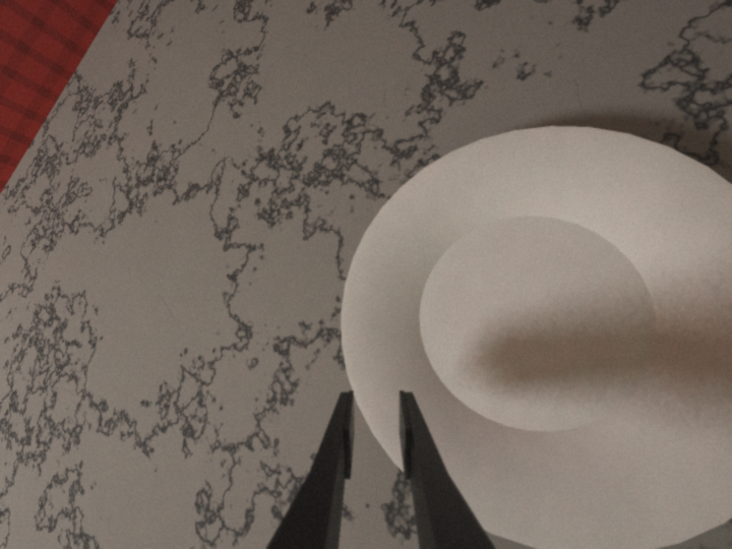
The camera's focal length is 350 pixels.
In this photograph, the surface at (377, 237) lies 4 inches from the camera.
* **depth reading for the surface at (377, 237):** 4 inches.
